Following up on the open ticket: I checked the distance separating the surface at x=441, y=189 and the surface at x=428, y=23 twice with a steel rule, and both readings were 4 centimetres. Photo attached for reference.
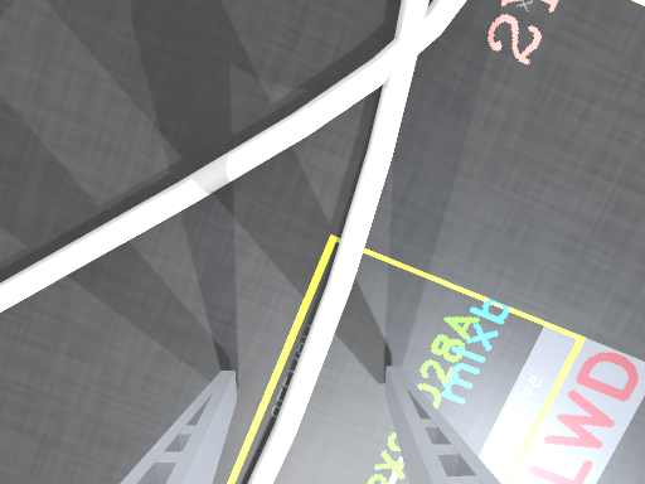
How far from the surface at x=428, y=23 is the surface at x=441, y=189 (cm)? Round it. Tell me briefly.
The answer is 4 centimetres.
